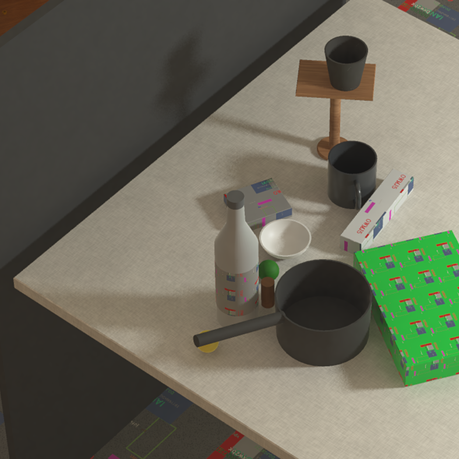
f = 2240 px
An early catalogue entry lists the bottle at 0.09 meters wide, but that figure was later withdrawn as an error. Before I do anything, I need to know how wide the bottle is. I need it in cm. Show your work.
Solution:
Distance ≈ 384.1 cm
Endpoints: (214, 258), (258, 258)
Size in the image = 258 − 214 = 44 px
Physical size = distance × size in the image ÷ focal length = 384.1 × 44 ÷ 2240 = 7.5 cm
